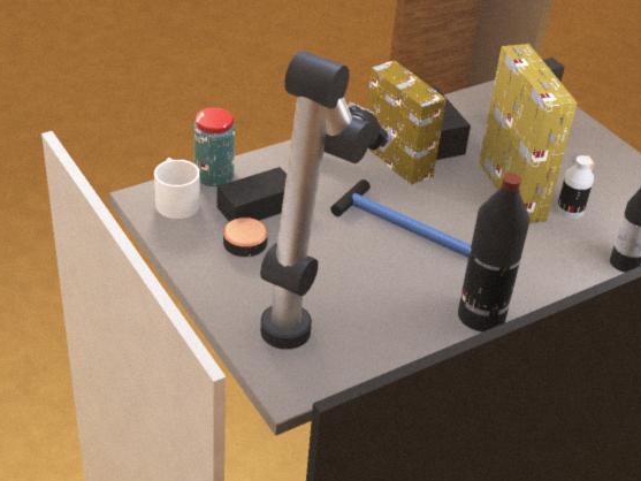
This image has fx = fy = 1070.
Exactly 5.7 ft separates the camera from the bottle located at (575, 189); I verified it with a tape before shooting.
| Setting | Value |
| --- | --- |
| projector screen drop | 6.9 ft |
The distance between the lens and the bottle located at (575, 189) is 5.7 ft.
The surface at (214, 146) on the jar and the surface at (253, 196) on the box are 0.4 ft apart.
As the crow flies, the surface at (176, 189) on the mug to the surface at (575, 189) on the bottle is 2.1 ft.
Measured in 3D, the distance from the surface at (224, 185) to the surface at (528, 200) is 1.6 ft.
